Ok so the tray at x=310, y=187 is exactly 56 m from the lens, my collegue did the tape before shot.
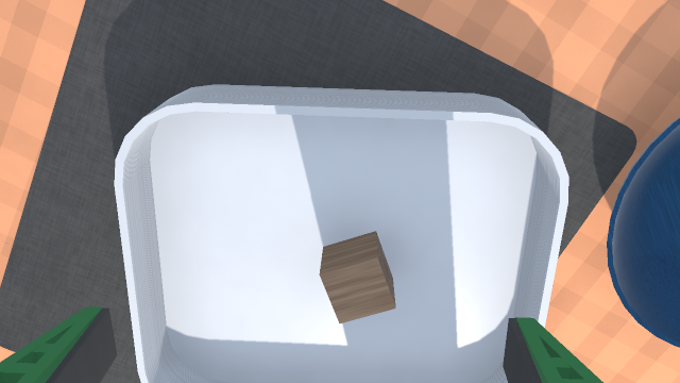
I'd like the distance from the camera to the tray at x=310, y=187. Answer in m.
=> I think there's been a mix-up: it looks like 0.364 m, not 56 m.
